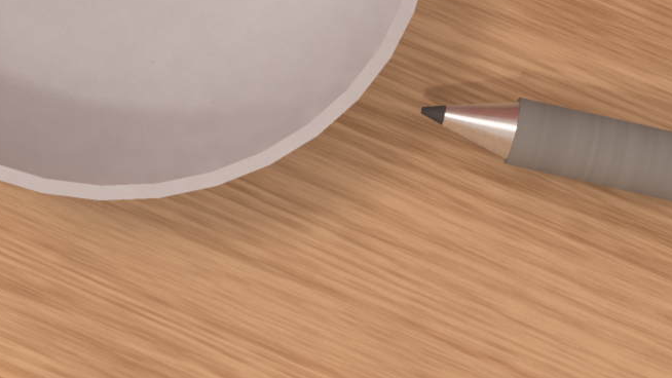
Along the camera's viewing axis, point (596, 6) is 0.42 meters out.
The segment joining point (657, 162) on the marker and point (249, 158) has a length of 0.09 meters.
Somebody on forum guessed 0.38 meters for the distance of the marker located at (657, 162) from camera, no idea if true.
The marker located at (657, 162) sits 0.4 meters from the camera.
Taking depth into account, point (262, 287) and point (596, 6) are 0.1 meters apart.
